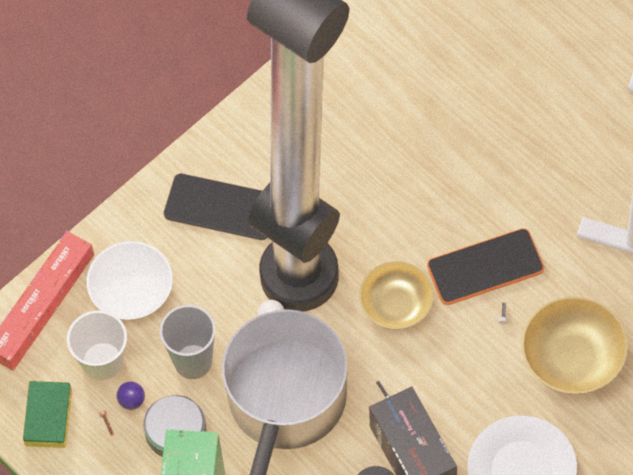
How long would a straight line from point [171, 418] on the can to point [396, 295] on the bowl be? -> 1.2 feet
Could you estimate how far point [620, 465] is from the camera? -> 13.4 feet
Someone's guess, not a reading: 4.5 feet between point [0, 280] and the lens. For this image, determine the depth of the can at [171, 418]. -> 13.5 feet
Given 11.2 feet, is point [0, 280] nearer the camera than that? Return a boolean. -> False
